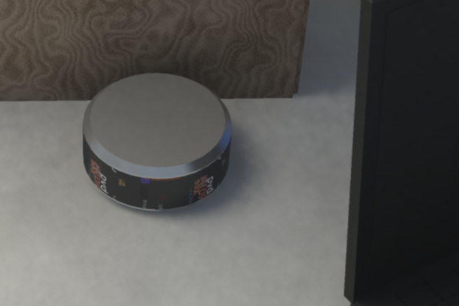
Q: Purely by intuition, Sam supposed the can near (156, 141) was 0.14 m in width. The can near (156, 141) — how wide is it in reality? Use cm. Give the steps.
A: Depth ≈ 81.1 cm
Endpoints: (83, 141), (230, 141)
Span in the image = 230 - 83 = 147 px
Focal length ≈ 1440 px
Physical span = depth · span in the image / focal length = 81.1 · 147 / 1440 = 8.3 cm
